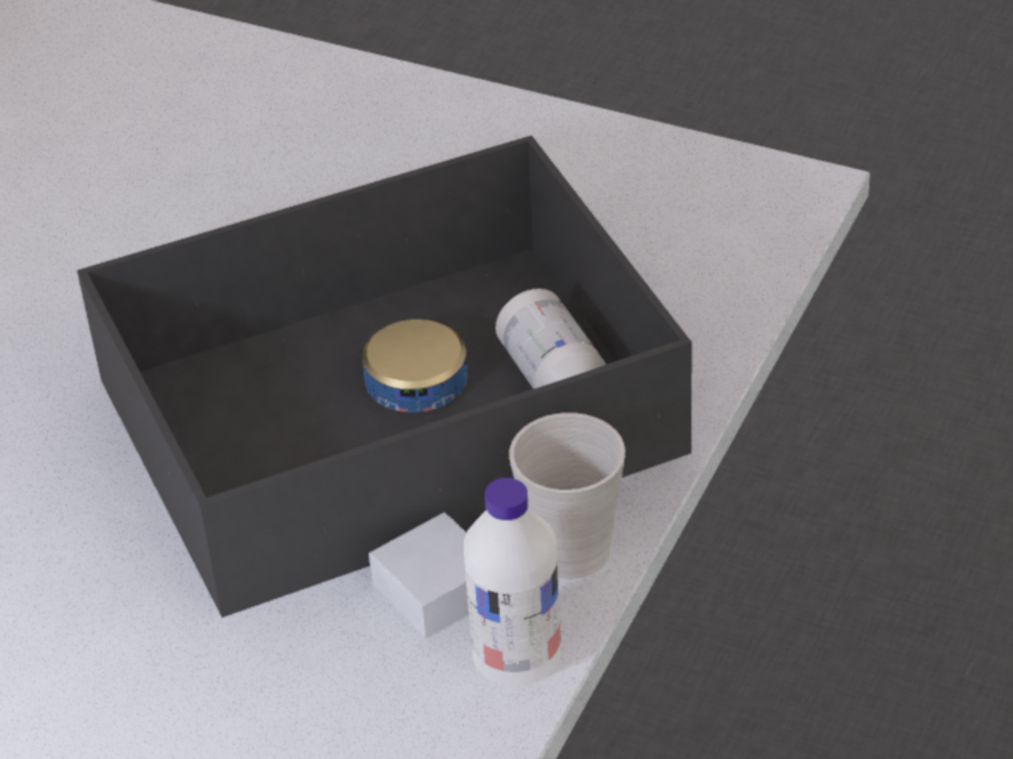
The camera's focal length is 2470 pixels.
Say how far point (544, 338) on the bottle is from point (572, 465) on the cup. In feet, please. 0.5 feet
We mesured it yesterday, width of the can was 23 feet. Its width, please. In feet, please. 23 feet can't be right. It looks like about 0.3 feet.
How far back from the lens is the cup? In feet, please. 6.2 feet
